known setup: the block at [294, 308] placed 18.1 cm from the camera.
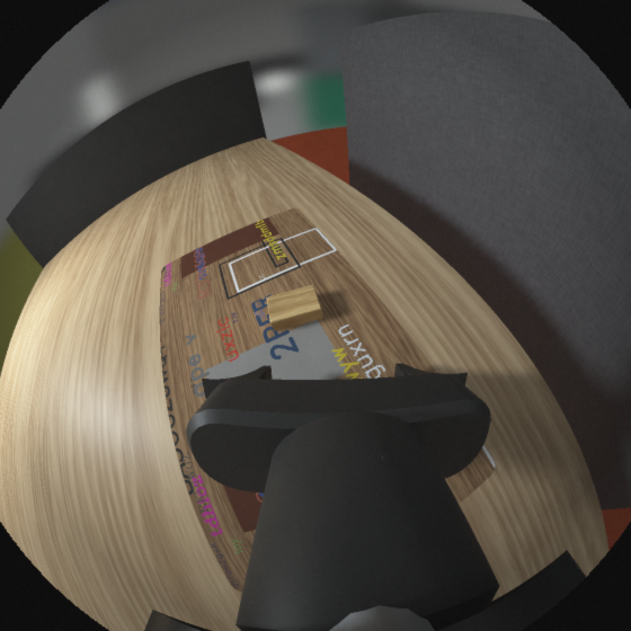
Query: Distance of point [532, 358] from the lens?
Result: 41.4 cm.
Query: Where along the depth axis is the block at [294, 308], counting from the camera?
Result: The depth is 18.1 cm.
